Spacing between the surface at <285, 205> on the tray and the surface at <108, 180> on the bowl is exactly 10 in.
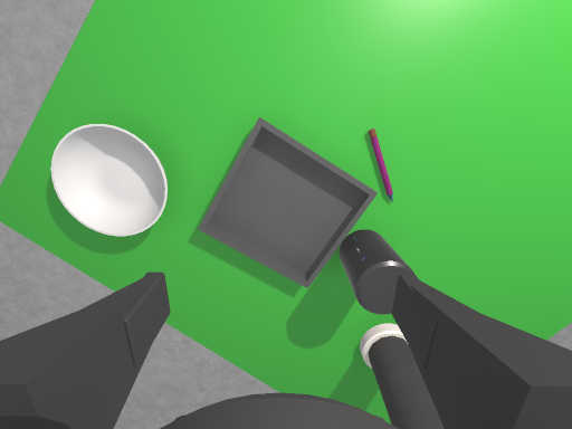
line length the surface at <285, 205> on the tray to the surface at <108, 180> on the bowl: 10 in.
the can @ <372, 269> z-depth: 12.2 in.
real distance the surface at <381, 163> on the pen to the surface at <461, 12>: 7.8 in.
